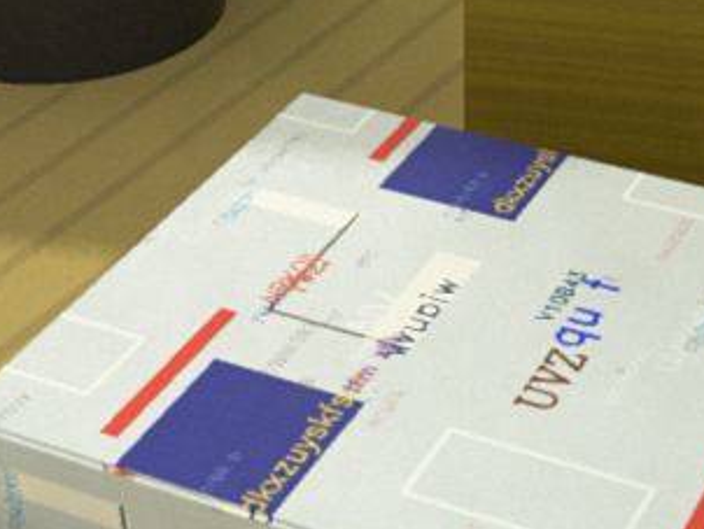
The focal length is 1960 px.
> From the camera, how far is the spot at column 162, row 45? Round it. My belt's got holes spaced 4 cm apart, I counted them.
51 cm
